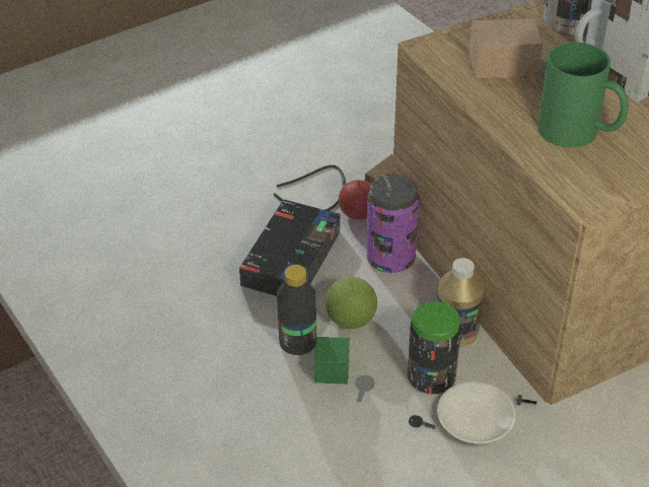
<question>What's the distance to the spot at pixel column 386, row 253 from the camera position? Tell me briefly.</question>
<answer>Roughly 1.78 m from the viewpoint.</answer>
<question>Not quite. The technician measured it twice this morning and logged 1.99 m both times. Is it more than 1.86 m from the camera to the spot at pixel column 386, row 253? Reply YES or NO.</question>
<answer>YES</answer>
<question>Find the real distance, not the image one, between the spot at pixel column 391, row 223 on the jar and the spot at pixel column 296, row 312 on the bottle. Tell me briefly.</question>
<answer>Straight line: 0.24 m.</answer>
